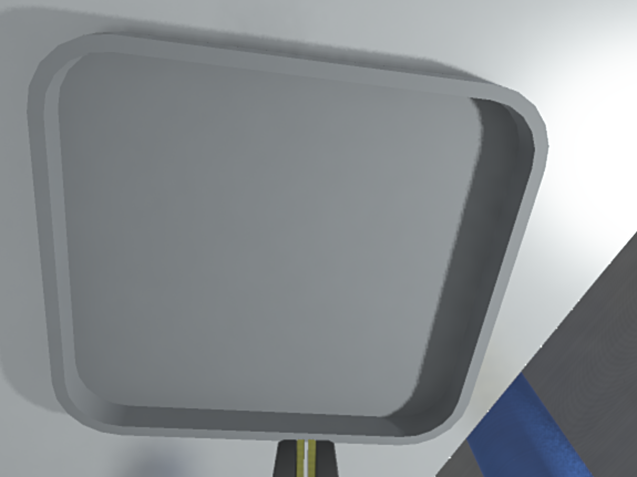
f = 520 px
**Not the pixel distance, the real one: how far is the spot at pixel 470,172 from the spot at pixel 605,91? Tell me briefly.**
~0.081 m

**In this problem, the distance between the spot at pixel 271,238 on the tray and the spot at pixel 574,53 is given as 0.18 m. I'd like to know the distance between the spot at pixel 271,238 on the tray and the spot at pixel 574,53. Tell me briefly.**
I get 0.18 m.

